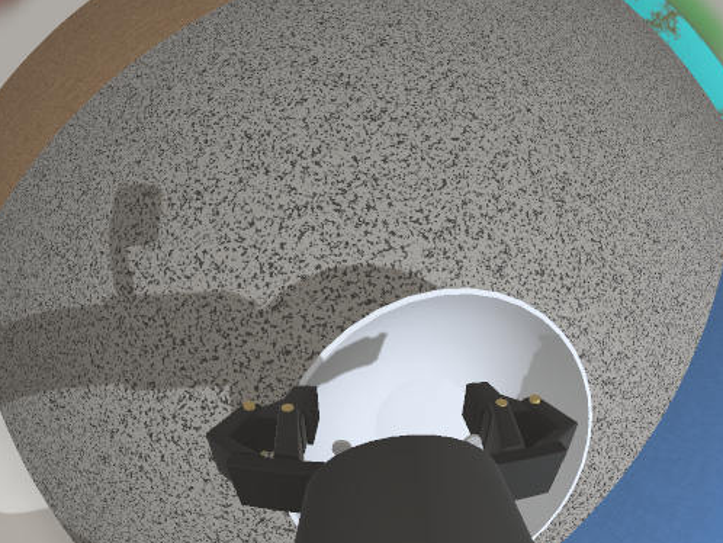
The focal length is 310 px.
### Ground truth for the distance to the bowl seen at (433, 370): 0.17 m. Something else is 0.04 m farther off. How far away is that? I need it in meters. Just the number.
0.21

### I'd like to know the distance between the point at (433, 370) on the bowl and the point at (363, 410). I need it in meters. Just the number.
0.046

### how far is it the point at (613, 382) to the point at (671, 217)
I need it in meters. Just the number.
0.201

